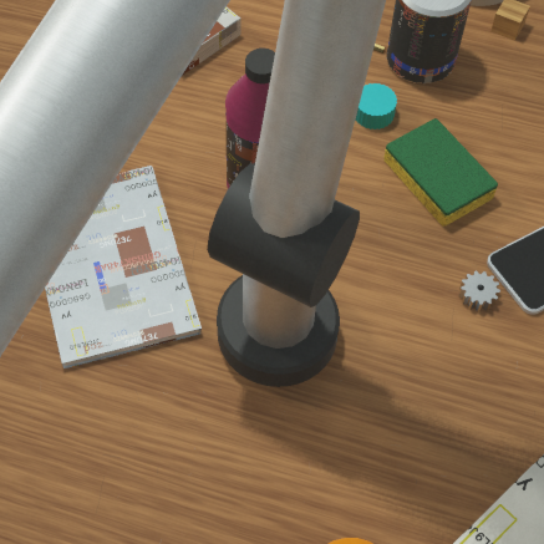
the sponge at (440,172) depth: 43 in
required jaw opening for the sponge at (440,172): 2.7 in
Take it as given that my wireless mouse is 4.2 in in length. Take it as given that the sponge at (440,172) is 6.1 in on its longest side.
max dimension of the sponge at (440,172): 6.1 in
